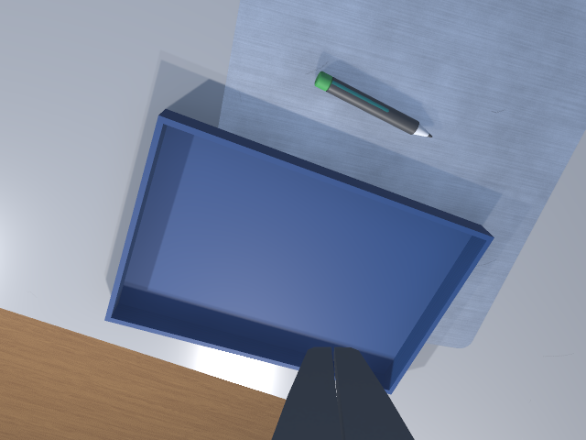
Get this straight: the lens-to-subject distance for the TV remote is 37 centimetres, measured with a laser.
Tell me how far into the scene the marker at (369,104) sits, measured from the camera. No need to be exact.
About 34 centimetres.
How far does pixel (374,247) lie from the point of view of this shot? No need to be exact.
The camera is 41 centimetres from pixel (374,247).
